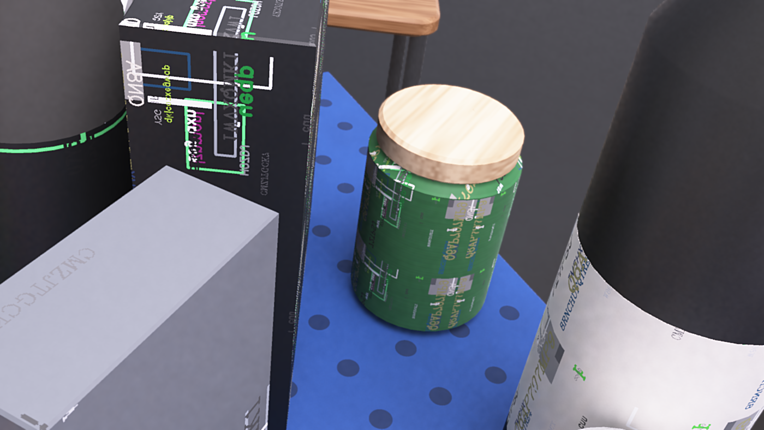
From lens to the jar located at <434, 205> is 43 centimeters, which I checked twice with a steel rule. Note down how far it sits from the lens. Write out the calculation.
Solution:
Distance from the camera = 43.0 cm (as stated)
Answer: 43.0 cm
